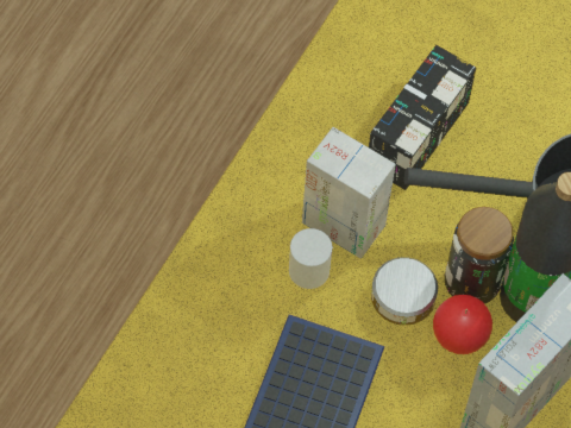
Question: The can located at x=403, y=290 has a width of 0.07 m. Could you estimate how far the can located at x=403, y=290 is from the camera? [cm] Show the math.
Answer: Actual size: about 7.0 cm (as stated)
Opposite edges: (371, 291), (437, 291)
Apparent size = 437 - 371 = 66 px
Focal length: about 2010 px
Distance from the camera = focal length * actual size / apparent size = 2010 * 7.0 / 66 = 213.2 cm
